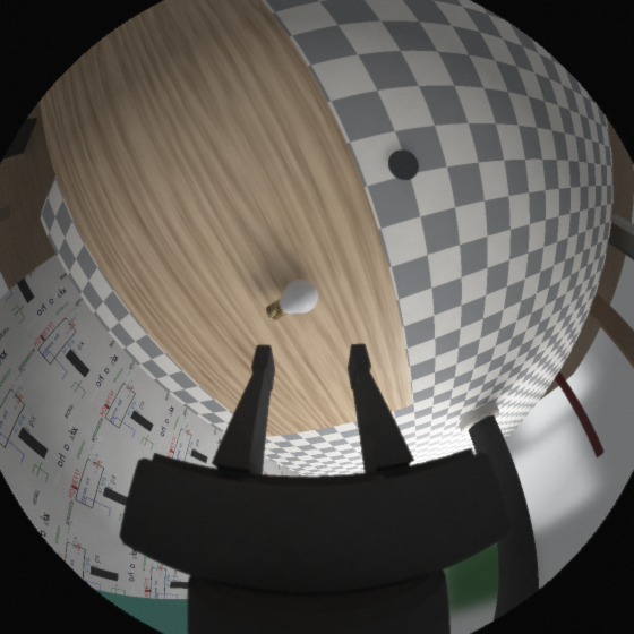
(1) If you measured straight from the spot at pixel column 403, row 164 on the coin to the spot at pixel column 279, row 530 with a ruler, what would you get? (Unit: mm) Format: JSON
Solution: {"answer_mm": 166}
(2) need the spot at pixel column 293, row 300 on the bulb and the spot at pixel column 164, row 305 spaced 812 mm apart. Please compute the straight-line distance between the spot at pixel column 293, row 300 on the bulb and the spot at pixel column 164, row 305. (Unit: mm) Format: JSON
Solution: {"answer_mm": 118}
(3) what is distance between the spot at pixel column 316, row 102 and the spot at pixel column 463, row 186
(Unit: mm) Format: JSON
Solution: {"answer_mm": 108}
